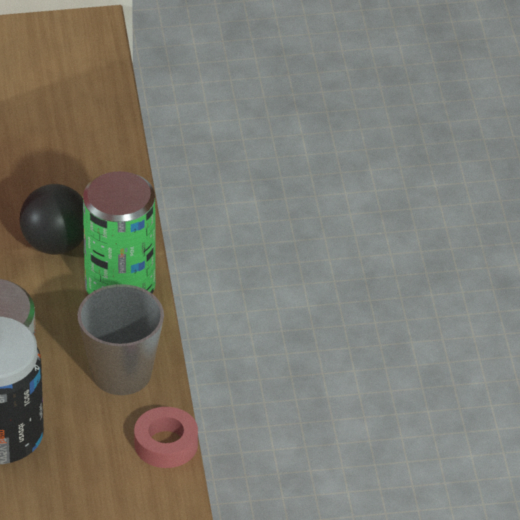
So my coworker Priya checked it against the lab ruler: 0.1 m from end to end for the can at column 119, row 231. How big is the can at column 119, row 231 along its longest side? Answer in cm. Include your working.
True size ≈ 10.0 cm, as given
No estimate is needed, so the answer is 10.0 cm.
